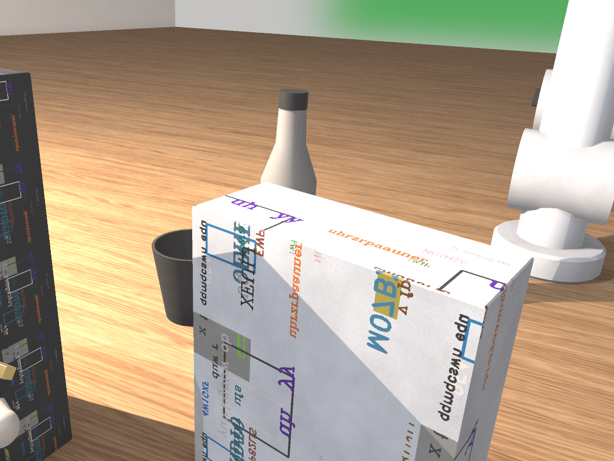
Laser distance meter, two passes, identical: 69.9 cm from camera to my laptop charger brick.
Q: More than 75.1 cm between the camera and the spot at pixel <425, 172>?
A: yes
